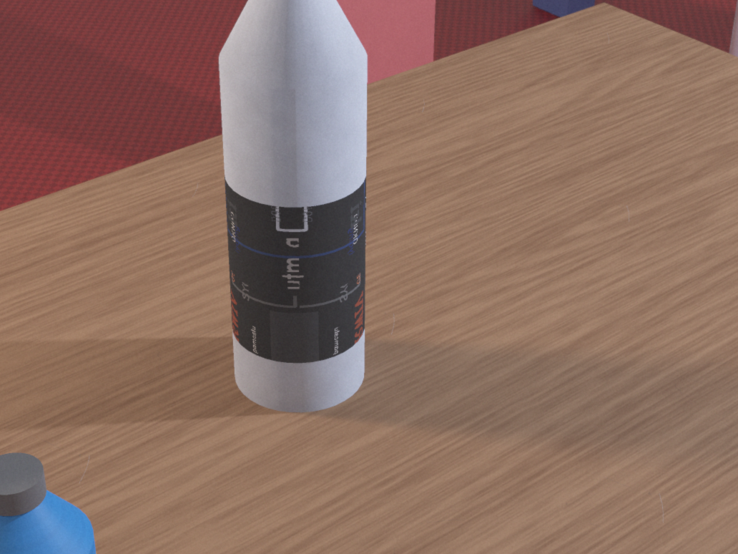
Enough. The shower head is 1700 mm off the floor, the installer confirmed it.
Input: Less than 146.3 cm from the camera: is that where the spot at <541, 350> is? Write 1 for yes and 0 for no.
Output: 1
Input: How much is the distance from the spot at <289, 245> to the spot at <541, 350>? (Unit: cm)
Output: 22.5 cm
